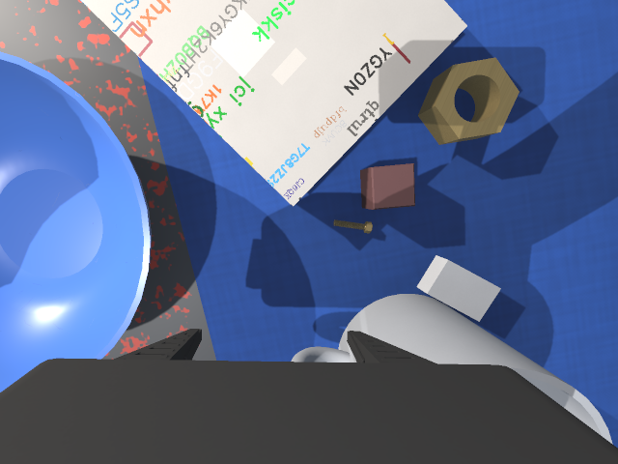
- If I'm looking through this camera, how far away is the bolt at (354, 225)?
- 0.192m
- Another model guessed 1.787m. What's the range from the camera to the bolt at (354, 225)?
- 0.192m
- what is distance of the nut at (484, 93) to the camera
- 0.187m
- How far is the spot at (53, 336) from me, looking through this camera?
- 0.161m
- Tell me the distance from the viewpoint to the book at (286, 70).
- 0.157m
